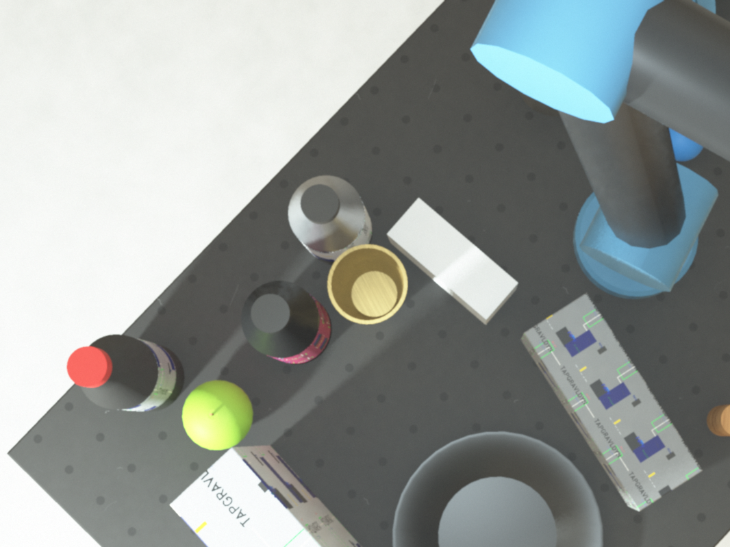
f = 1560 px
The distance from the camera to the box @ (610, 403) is 4.2 ft.
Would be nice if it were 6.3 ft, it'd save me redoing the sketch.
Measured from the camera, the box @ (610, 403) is 4.2 ft away.
